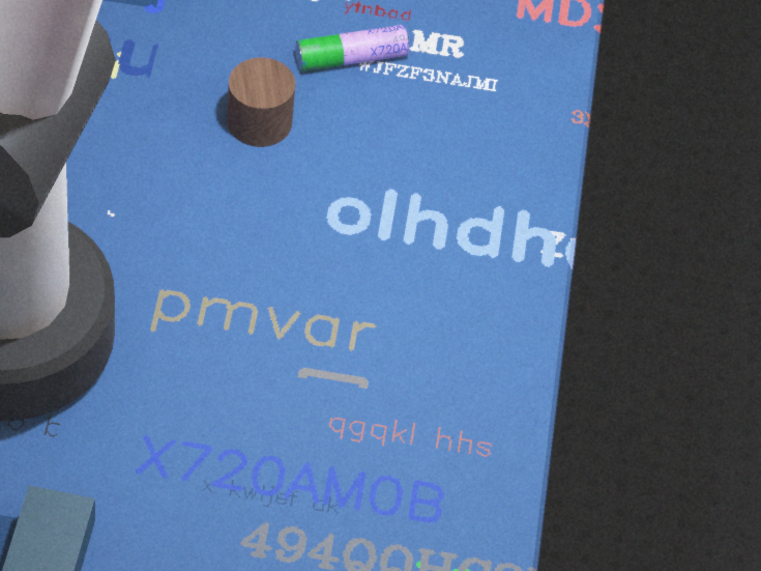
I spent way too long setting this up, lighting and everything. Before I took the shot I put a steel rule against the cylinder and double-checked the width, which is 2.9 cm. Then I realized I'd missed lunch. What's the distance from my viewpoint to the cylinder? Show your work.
Physical size ≈ 2.9 cm (as stated)
Endpoints: (228, 100), (293, 103)
Size in pixels = √((293 - 228)² + (103 - 100)²) = 65 px
Focal length ≈ 2560 px
Distance from the camera = focal length · physical size / size in pixels = 2560 · 2.9 / 65 = 114.2 cm
